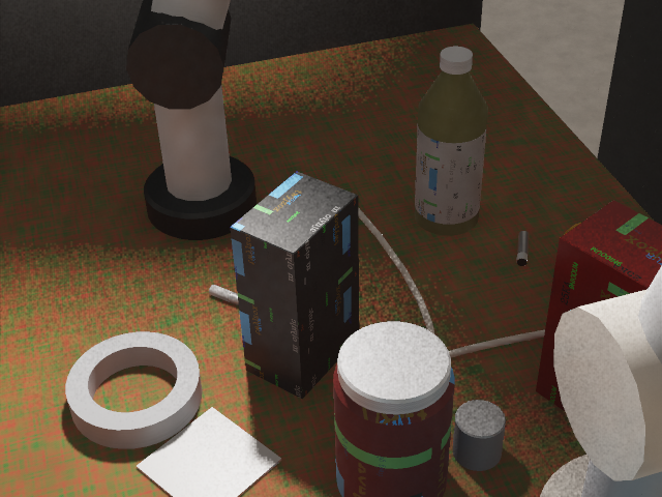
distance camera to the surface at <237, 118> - 122.3 cm
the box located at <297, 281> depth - 79.3 cm
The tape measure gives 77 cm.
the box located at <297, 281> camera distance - 77 cm
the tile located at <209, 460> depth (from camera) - 80.3 cm
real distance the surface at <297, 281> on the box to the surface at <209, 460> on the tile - 16.2 cm
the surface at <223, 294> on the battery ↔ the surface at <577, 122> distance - 158.4 cm
